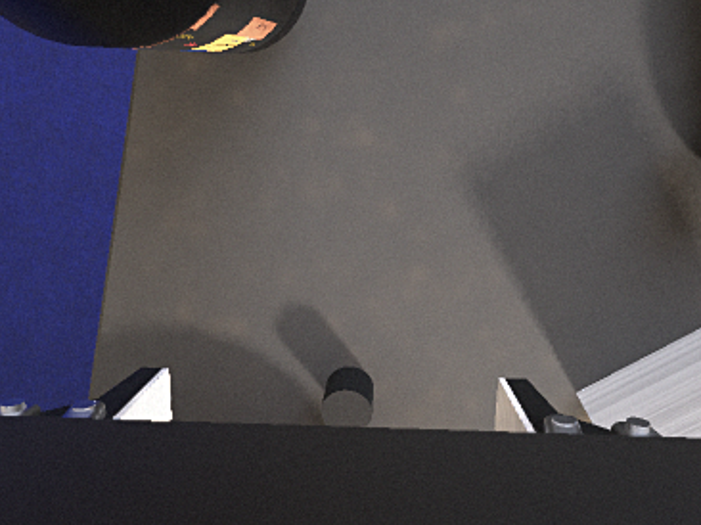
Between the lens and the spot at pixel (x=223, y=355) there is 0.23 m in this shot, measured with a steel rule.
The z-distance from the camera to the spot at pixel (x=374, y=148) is 0.199 m.
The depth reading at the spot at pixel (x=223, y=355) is 0.23 m.
